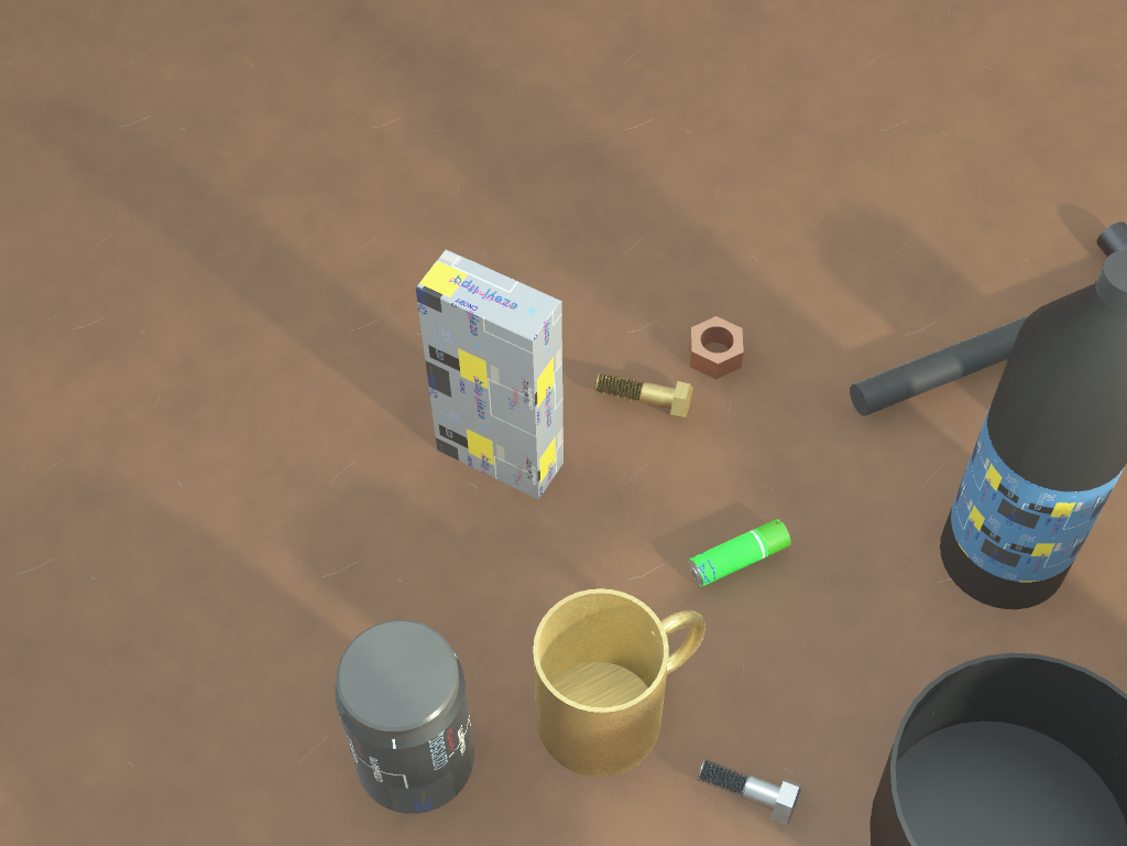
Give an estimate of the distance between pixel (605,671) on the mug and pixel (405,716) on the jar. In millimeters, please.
194 millimetres
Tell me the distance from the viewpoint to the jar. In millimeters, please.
913 millimetres
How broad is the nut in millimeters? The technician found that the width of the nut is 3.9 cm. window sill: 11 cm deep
39 millimetres
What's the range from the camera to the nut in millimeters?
1228 millimetres
